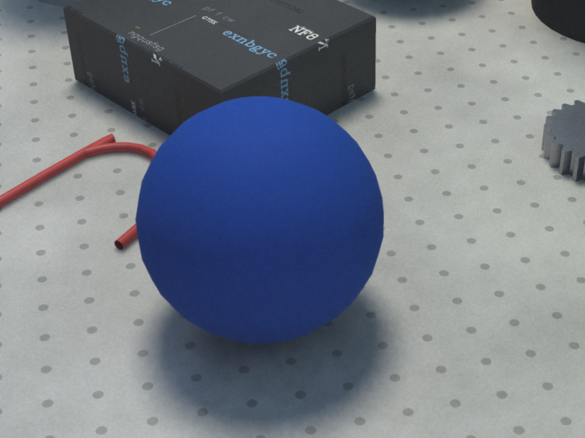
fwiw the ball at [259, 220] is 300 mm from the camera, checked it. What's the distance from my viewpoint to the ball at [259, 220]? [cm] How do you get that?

Depth ≈ 30.0 cm (as stated)
So the depth is 30.0 cm.
